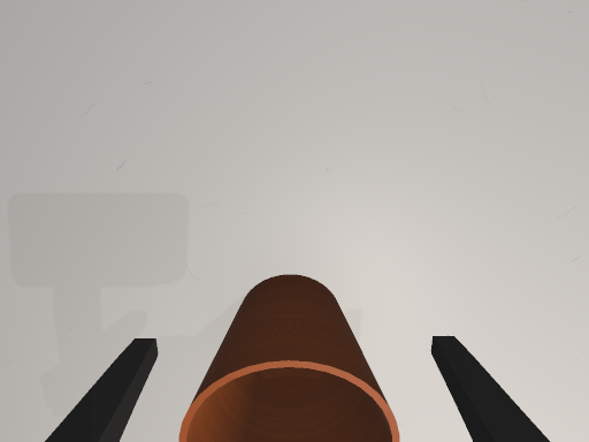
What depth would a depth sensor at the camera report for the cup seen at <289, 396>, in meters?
Approximately 0.231 metres.
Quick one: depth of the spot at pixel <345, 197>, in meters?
Close to 0.219 metres.
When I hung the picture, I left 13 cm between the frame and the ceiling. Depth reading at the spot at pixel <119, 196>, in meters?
Around 0.218 metres.
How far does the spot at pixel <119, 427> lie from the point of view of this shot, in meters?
Close to 0.117 metres.
